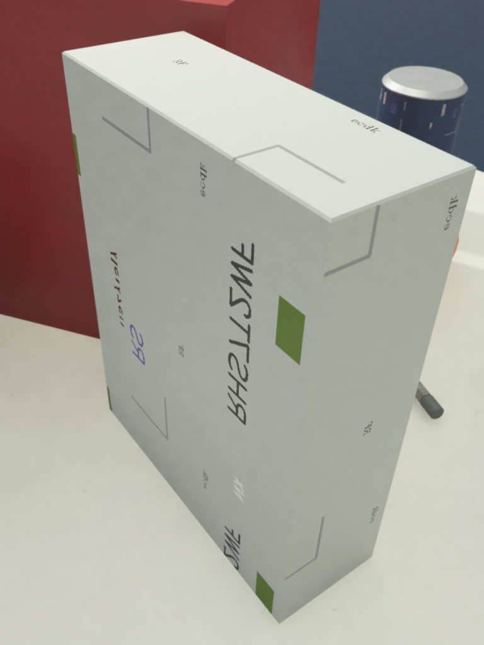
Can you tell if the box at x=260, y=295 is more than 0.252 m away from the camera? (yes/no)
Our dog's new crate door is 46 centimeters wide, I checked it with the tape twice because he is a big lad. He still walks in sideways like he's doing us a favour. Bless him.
No.
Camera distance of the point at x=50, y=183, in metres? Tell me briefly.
Roughly 0.389 m.
